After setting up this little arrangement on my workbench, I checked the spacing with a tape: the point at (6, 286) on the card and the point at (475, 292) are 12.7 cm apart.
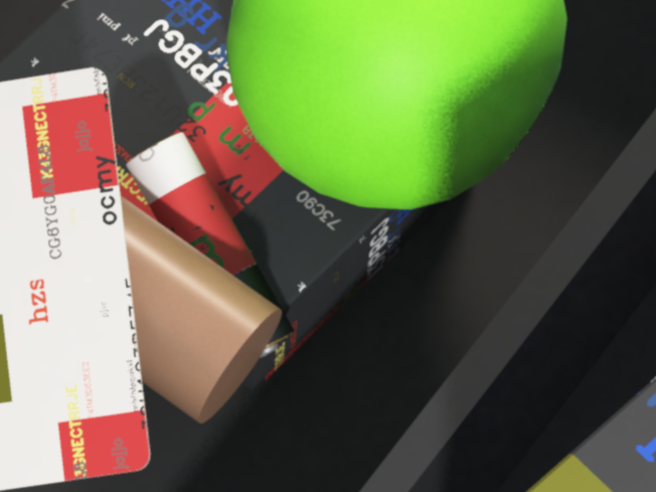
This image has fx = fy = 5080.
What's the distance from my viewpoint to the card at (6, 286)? around 107 cm
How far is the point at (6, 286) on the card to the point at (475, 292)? 12.7 cm
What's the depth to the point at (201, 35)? around 114 cm
